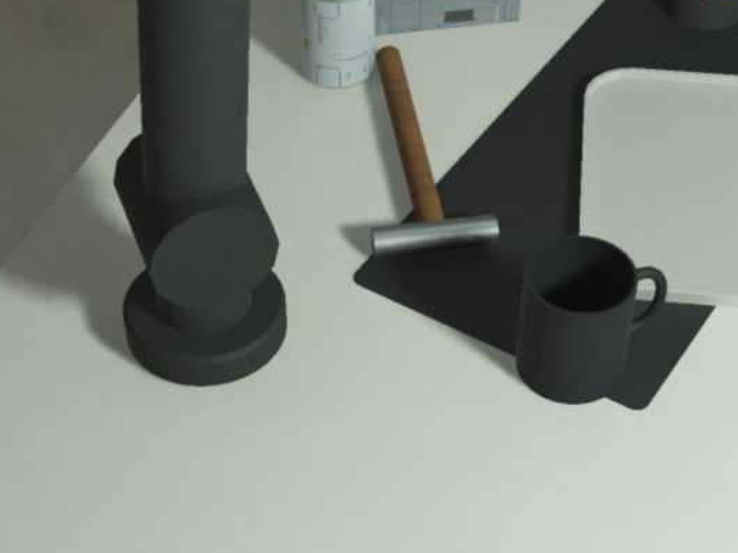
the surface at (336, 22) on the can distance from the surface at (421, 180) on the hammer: 18.8 cm.
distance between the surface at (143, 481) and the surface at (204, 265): 17.6 cm.
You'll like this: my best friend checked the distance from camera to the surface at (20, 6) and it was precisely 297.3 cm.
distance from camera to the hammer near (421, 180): 149.1 cm.
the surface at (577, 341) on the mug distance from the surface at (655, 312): 10.3 cm.
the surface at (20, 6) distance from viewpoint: 297.3 cm.
